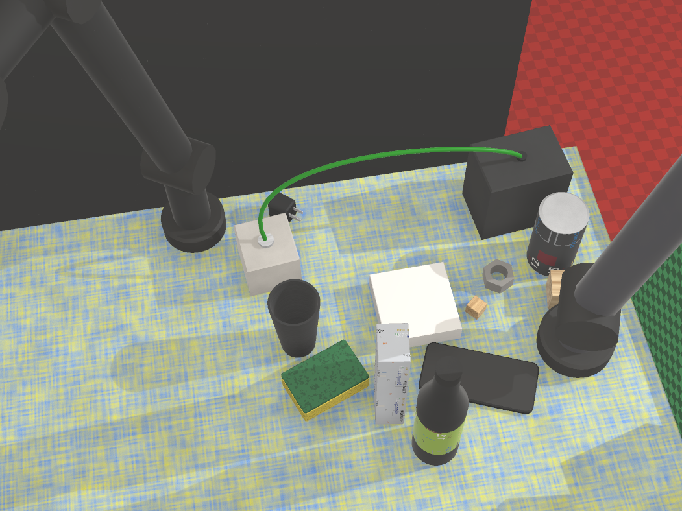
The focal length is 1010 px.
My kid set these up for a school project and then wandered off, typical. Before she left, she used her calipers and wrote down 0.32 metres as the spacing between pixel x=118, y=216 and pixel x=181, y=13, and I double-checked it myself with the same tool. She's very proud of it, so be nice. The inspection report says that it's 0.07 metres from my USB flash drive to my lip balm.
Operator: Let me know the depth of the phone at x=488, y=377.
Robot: 1.24 metres from the camera.
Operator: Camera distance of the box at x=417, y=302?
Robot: The depth is 1.27 metres.
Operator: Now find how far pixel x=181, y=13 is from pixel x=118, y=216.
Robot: I get 0.32 metres.
